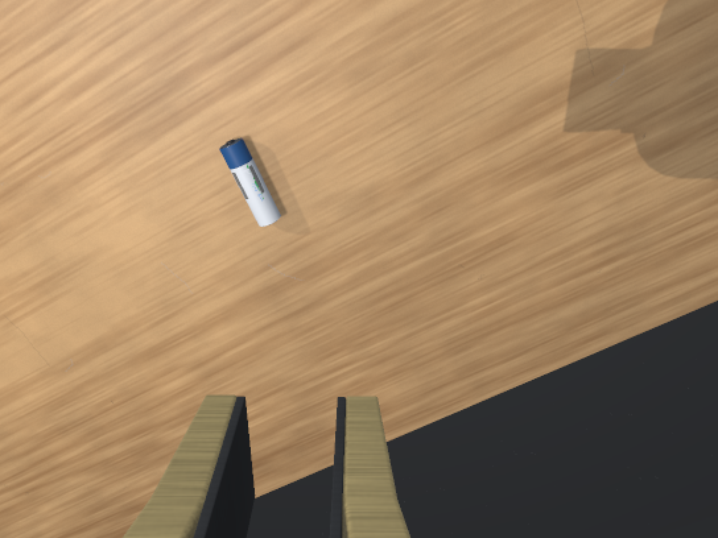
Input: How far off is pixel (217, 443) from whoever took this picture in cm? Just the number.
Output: 7.8
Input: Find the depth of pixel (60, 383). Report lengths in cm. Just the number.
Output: 38.7
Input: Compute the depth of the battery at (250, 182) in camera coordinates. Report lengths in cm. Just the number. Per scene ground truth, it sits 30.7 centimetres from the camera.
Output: 30.7
